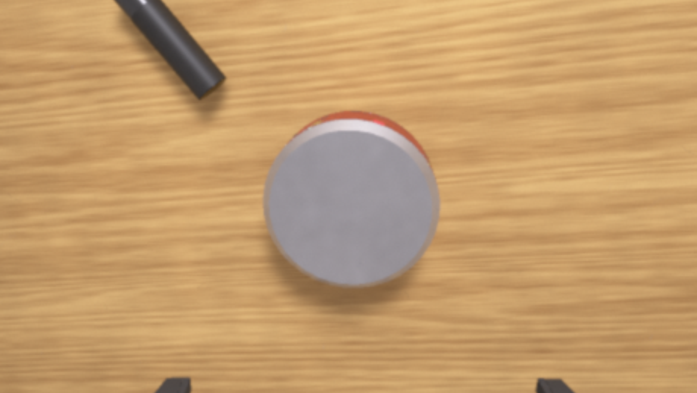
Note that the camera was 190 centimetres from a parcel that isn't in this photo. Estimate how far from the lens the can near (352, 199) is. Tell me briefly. Roughly 23.9 centimetres from the viewpoint.
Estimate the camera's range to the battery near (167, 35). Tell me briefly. 23.7 centimetres or so.
